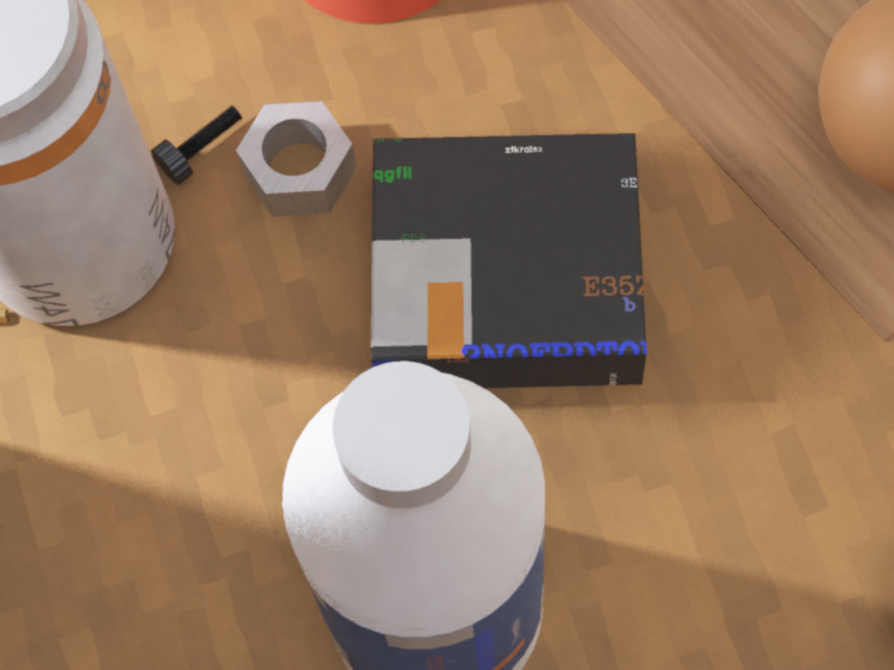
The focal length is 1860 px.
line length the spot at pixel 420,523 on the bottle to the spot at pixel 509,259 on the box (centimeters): 16.2
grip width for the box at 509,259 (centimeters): 8.2
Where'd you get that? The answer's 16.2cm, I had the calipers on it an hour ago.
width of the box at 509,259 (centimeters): 16.2
